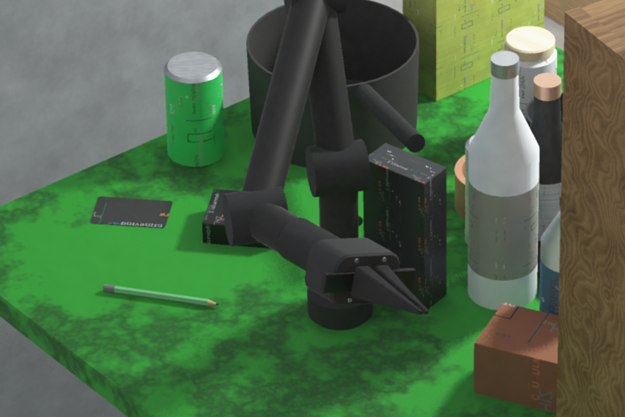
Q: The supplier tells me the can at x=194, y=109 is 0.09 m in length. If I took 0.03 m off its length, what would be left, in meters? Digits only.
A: 0.06
